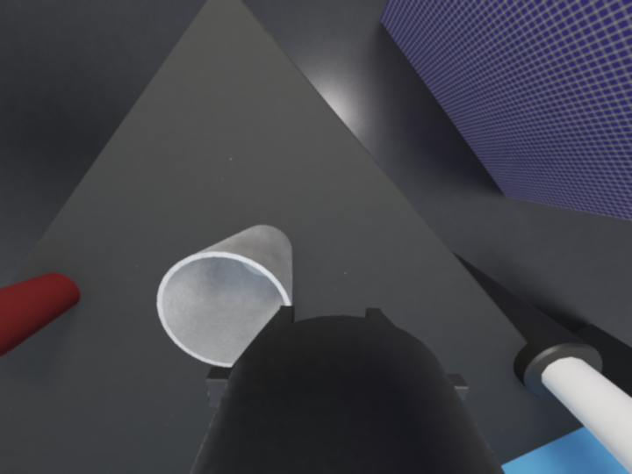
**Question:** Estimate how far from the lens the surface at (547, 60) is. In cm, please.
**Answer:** About 40.1 centimeters.

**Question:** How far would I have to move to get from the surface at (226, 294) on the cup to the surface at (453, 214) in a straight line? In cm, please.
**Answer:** About 87.8 centimeters.

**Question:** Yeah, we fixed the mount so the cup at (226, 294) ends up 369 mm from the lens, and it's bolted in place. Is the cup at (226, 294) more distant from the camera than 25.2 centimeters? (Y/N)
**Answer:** Y.

